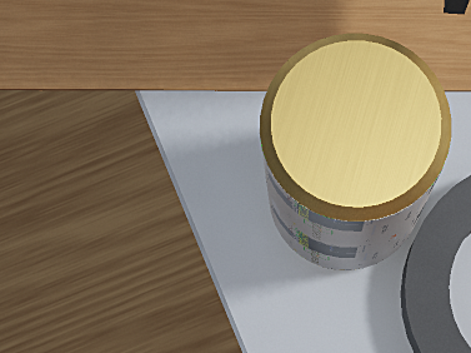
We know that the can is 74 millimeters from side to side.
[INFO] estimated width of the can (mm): 74
